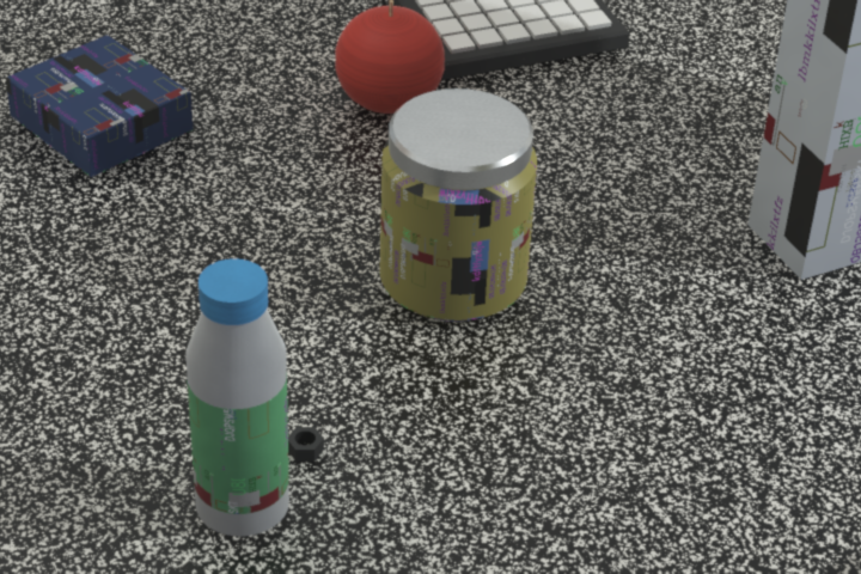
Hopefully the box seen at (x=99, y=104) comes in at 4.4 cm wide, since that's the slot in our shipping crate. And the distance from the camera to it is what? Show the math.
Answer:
Real size ≈ 8.4 cm
Edge pixels: (35, 133), (163, 74)
Size in the image = √((163 − 35)² + (133 − 74)²) = 141 px
Focal length ≈ 1890 px
Distance from the camera = focal length × real size ÷ size in the image = 1890 × 8.4 ÷ 141 = 112.6 cm
